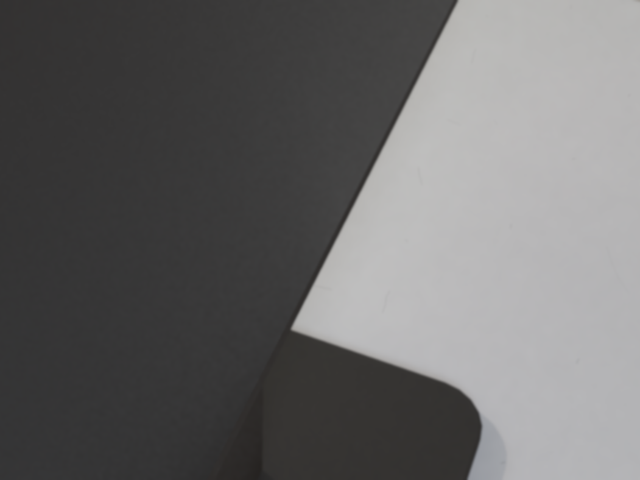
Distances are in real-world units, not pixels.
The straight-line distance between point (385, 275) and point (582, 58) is 243 mm.
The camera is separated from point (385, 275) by 601 mm.
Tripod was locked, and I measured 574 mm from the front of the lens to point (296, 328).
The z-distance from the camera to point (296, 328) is 574 mm.
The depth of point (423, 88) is 709 mm.
